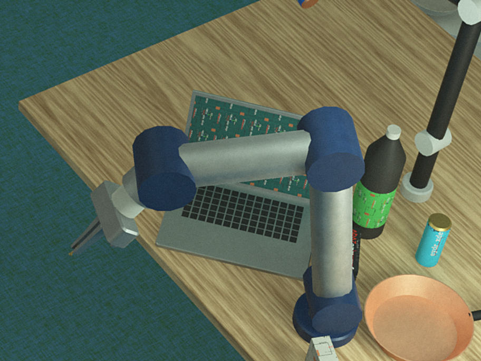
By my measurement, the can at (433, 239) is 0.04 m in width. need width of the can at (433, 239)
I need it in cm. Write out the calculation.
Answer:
Actual span ≈ 4.0 cm (as stated)
There's nothing to calculate: the width is 4.0 cm.
